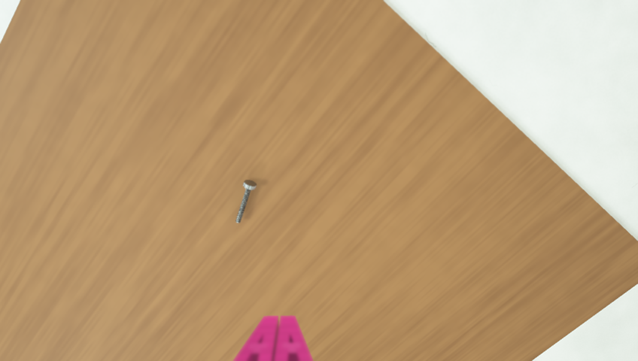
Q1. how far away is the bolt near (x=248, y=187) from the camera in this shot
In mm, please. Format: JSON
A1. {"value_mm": 217}

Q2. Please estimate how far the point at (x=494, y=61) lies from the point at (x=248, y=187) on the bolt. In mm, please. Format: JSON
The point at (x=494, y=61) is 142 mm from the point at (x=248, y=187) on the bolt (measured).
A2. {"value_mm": 142}

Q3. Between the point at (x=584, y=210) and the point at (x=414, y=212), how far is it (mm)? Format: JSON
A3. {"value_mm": 103}

